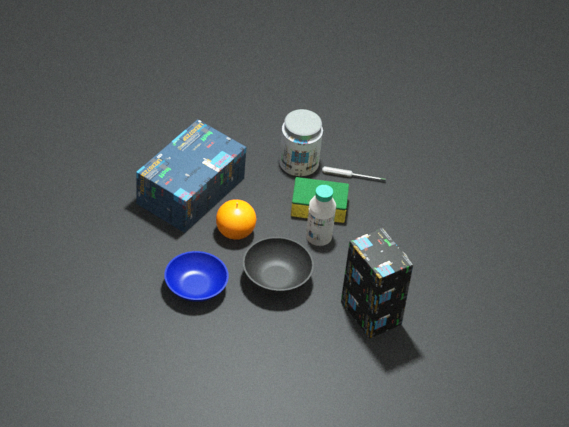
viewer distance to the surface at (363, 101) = 3.13 m
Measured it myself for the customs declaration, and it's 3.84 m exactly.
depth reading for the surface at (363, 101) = 3.84 m
